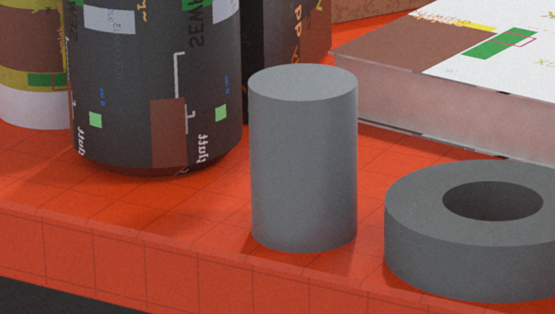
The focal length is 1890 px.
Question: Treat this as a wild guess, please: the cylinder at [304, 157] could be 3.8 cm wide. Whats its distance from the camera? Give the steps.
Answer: Physical size ≈ 3.5 cm
Edges: (249, 158), (357, 158)
Size in the image = 357 − 249 = 108 px
Distance from the camera = focal length × physical size ÷ size in the image = 1890 × 3.5 ÷ 108 = 61.2 cm
